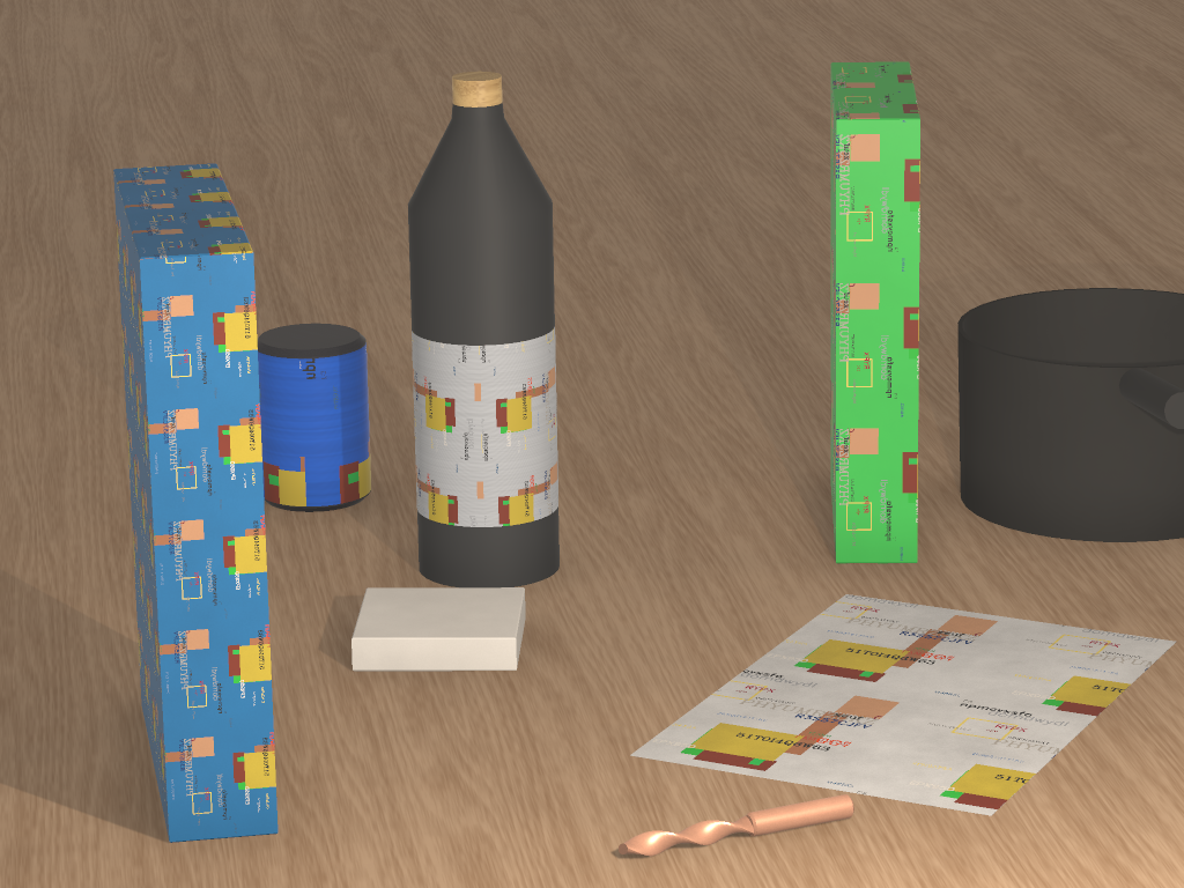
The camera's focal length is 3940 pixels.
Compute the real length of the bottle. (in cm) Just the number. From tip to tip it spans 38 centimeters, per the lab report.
38
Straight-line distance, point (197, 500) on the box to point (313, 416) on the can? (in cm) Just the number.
69
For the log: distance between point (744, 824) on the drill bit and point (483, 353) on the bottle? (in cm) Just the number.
55
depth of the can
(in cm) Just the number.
308
